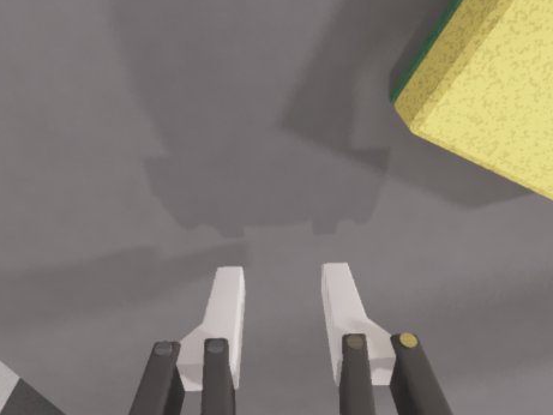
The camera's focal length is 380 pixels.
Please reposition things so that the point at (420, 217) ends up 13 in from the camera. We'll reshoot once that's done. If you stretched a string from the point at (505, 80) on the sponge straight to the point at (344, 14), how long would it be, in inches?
approx. 1.9 in
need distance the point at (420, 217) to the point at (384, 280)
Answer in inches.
approx. 1.5 in
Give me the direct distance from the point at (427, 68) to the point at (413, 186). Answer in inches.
approx. 2 in
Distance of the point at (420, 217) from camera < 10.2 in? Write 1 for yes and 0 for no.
1
